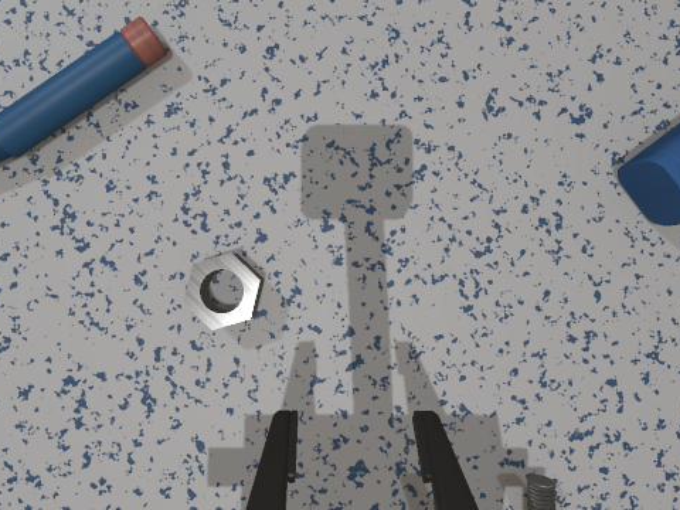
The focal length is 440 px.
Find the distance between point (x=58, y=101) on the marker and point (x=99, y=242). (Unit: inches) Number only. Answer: 2.2
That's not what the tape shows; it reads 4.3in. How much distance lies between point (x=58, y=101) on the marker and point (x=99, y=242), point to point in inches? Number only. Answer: 4.3
